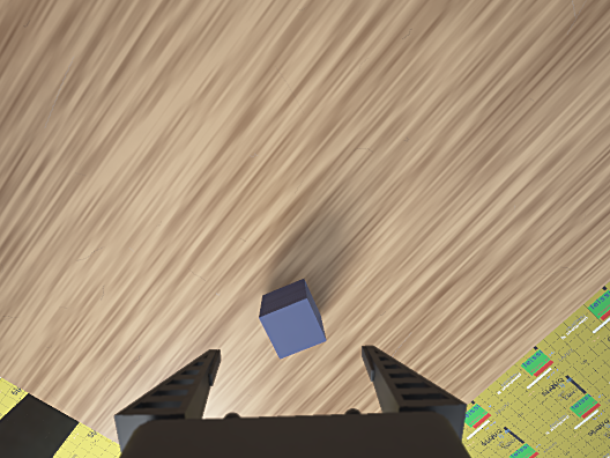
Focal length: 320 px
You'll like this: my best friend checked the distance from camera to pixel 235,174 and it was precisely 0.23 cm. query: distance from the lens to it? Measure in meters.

It looks closer to 0.23 meters, so I'd double-check that 0.23 cm.

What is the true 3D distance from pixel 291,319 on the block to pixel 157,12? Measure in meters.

0.218 meters

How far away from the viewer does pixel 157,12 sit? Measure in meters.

0.204 meters

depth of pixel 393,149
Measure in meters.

0.233 meters

